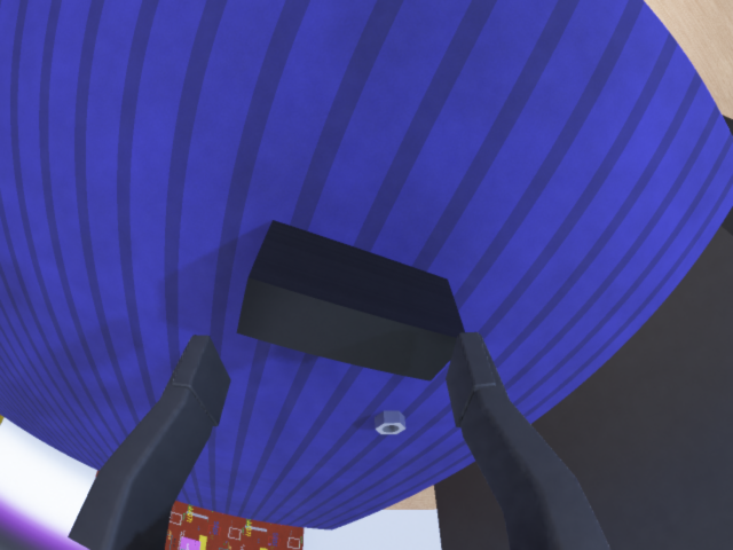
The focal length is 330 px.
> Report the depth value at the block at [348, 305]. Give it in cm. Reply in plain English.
It's about 11cm away.
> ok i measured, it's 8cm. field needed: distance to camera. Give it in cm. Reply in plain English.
The camera is 8cm from the block at [348, 305].
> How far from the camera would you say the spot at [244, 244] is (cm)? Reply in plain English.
It's 10cm away.
